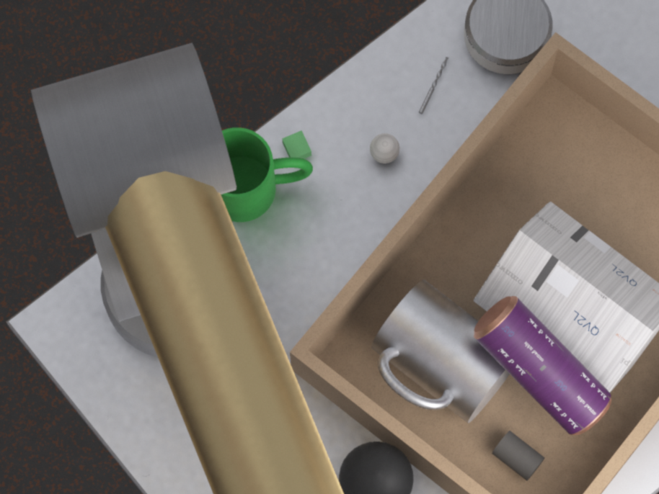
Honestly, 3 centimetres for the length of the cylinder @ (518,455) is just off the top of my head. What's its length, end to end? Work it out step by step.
Distance ≈ 207.2 cm
Endpoints: (500, 441), (535, 469)
Span in the image = √((535 - 500)² + (469 - 441)²) = 45 px
Focal length ≈ 2250 px
Physical span = distance × span in the image / focal length = 207.2 × 45 / 2250 = 4.1 cm
